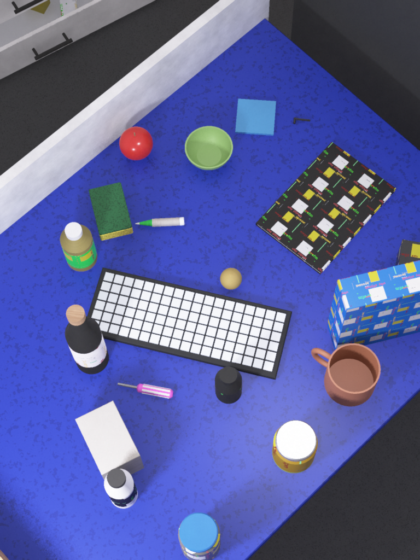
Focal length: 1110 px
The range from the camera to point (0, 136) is 2.95 m.
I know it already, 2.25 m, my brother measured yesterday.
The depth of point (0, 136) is 2.25 m.
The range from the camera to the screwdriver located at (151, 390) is 1.49 m.
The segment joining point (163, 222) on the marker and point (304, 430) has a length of 0.38 m.
